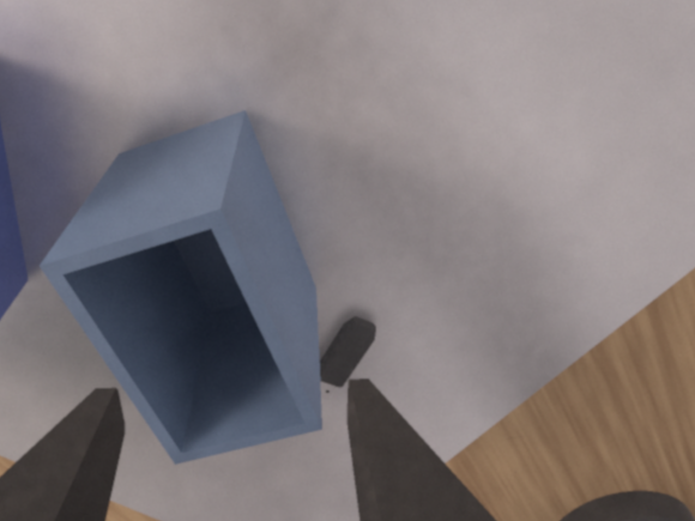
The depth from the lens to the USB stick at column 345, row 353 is 11.4 inches.
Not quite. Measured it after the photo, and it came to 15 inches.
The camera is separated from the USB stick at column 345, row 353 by 15 inches.
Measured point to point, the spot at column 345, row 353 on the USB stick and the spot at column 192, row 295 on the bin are 4.2 inches apart.
